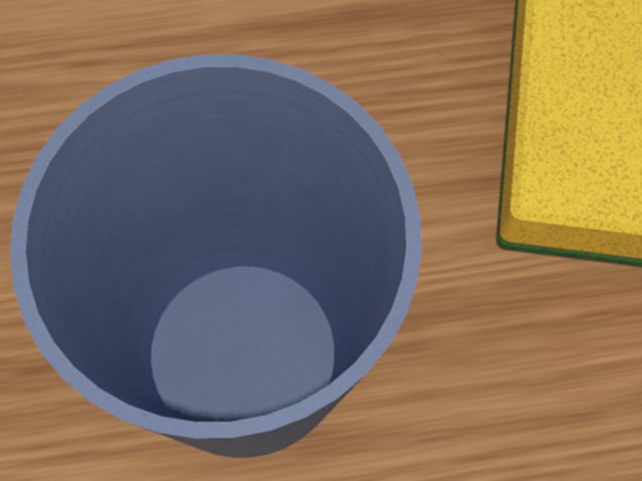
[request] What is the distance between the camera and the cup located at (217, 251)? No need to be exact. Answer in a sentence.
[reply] Seen from the camera, the cup located at (217, 251) lies at a depth of 31cm.
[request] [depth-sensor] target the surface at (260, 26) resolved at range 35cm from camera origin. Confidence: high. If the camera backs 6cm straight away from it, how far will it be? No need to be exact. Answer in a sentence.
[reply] That comes to 41cm.
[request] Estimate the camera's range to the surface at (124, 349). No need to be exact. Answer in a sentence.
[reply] The camera sees the surface at (124, 349) at a depth of 28cm.
